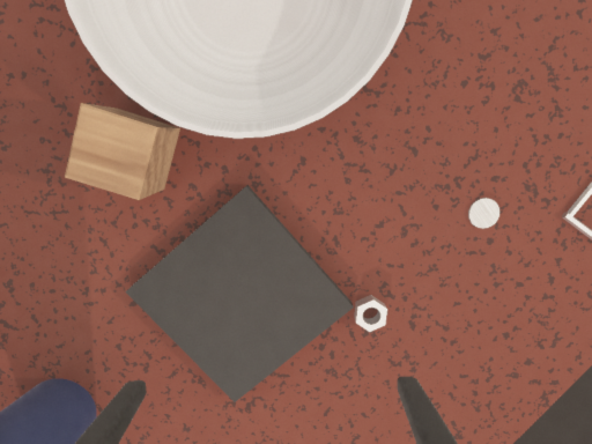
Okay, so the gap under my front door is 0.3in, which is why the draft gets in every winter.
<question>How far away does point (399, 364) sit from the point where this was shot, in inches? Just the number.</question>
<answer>12.3</answer>
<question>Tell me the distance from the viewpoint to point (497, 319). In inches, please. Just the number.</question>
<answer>12.1</answer>
